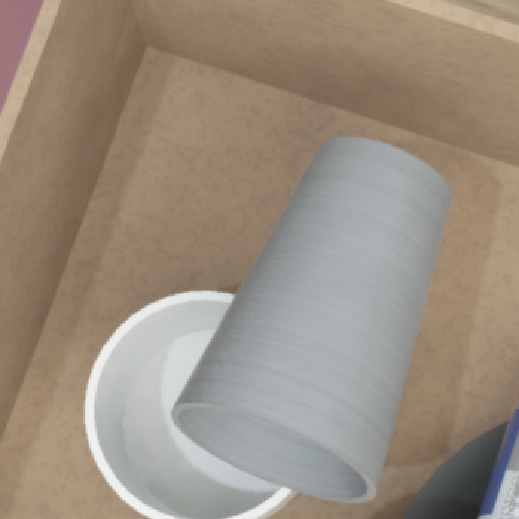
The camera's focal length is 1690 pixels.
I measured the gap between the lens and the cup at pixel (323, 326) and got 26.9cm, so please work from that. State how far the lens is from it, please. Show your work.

Depth ≈ 26.9 cm (as stated)
So the depth is 26.9 cm.
